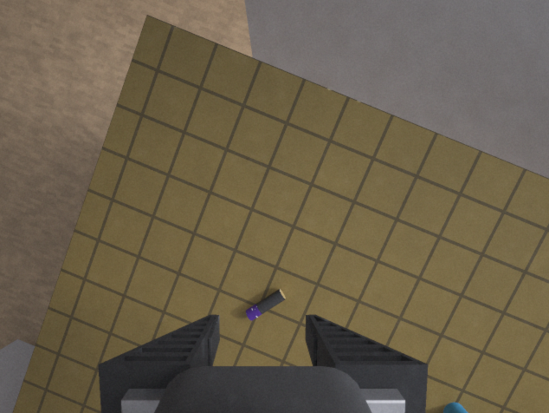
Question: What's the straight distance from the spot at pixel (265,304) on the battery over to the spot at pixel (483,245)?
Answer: It comes to 26.9 centimeters.

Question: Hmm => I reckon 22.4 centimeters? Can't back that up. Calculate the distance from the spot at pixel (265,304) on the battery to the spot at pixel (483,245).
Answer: About 26.9 centimeters, straight-line.

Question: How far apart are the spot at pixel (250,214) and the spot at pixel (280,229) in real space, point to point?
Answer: Roughly 4.1 centimeters.

